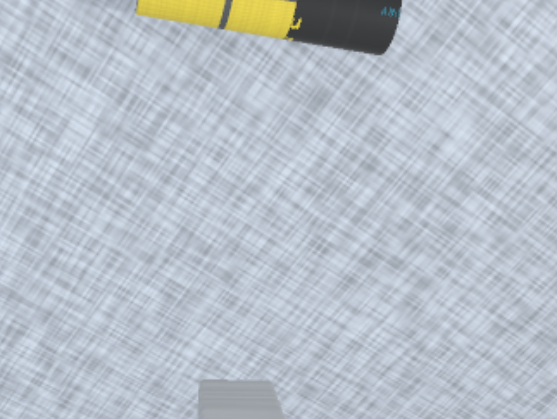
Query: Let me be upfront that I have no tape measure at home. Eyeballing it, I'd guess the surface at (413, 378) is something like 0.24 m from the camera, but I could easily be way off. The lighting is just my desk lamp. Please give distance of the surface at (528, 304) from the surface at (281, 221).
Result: about 0.089 m
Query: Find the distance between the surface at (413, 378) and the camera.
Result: about 0.28 m
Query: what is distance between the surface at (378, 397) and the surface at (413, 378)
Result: about 0.013 m
